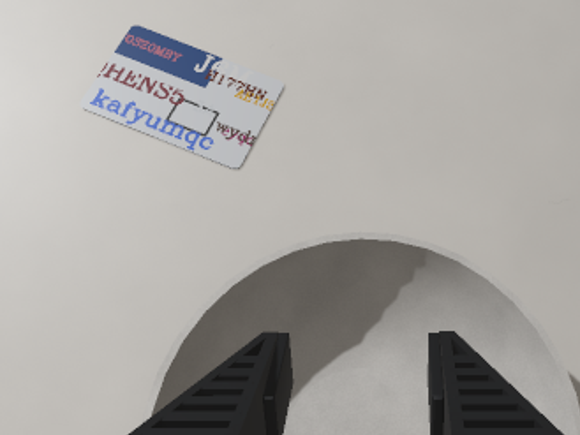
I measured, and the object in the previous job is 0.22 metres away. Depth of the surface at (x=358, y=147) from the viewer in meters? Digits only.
0.36
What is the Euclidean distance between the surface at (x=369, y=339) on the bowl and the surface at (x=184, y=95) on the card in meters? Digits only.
0.15
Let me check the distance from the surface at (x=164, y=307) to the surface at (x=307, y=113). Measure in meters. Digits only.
0.12
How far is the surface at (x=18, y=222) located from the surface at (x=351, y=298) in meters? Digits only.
0.16
